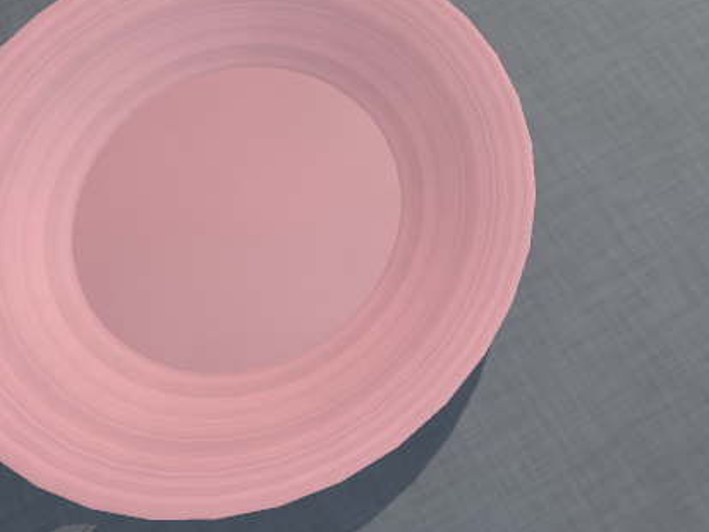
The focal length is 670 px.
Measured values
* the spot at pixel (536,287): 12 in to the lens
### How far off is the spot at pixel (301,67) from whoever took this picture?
14.1 in.

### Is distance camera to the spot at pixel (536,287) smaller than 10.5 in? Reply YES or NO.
NO.

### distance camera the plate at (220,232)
13.1 in.

